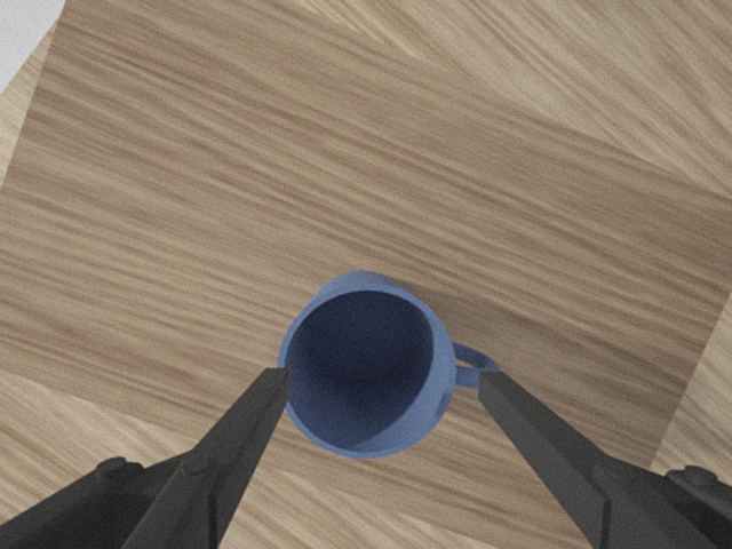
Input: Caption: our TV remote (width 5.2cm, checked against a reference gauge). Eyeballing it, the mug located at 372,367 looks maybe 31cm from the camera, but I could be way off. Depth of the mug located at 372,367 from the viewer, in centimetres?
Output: approx. 24.8cm
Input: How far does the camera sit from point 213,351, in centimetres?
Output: approx. 24.7cm
